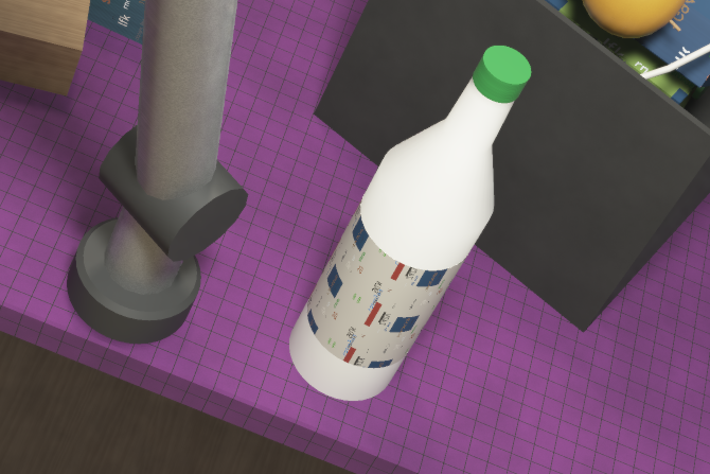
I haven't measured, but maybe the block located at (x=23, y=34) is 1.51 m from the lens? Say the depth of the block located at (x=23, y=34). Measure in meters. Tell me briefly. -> Depth: 1.41 m.
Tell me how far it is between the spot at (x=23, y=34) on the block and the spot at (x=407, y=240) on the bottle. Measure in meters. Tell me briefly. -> Approximately 0.34 m.
